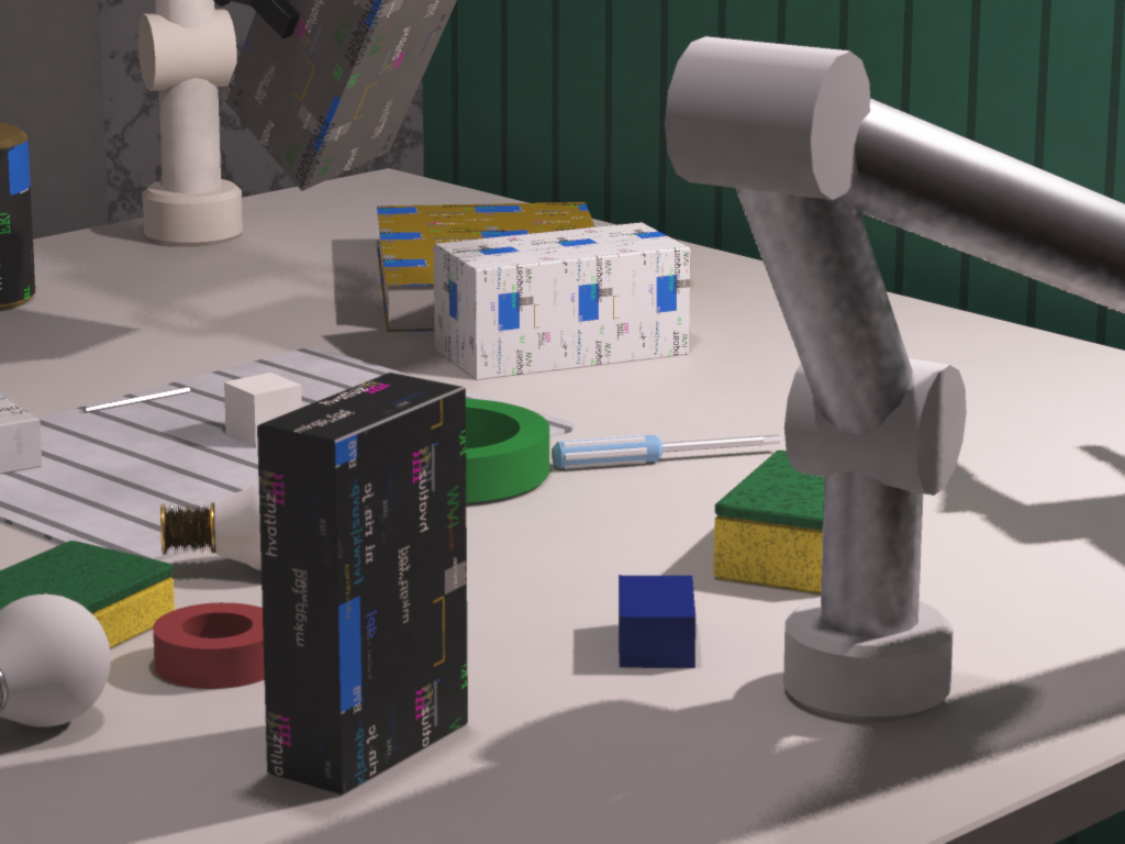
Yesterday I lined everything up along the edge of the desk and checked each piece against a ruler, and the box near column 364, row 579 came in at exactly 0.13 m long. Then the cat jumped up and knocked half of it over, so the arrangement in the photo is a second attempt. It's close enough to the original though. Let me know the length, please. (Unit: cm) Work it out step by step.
Physical size = 13.0 cm (from the question)
There's nothing to calculate: the length is 13.0 cm.
